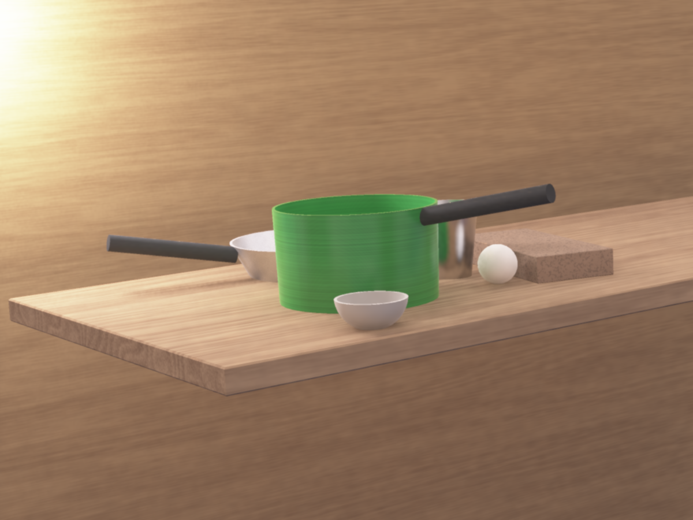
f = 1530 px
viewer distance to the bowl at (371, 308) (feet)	5.4
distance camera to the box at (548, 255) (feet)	6.2
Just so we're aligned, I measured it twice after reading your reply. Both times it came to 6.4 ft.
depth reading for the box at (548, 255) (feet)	6.4
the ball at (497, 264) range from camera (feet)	6.3
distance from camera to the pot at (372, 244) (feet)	5.9
